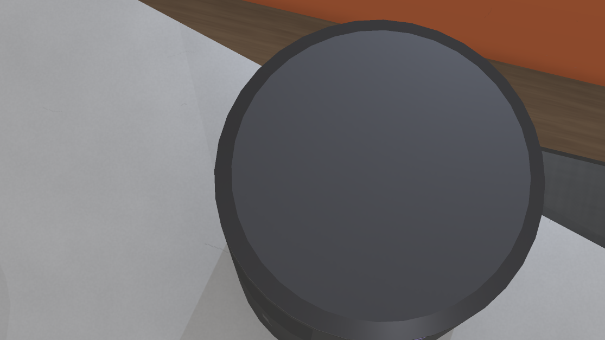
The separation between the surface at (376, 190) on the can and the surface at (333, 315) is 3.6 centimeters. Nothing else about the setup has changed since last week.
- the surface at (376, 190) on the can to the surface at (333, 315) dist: 3.6 centimeters.
